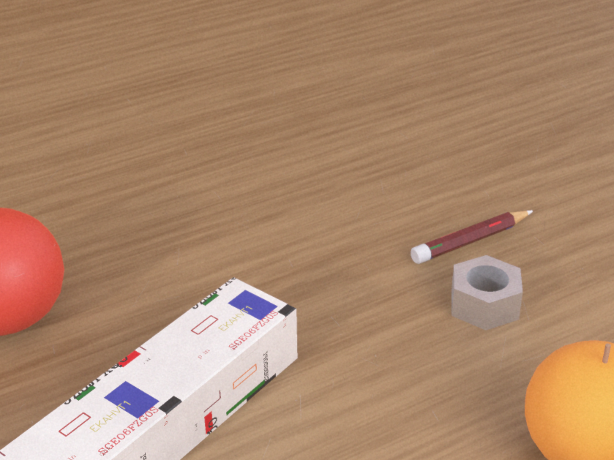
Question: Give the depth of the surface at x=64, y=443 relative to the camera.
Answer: 0.497 m

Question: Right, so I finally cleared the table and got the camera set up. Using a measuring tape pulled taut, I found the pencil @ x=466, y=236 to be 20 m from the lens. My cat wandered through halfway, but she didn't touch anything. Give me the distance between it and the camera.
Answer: 20 m can't be right. It looks like about 0.672 m.

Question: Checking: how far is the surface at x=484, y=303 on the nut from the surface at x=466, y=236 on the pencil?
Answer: 0.078 m

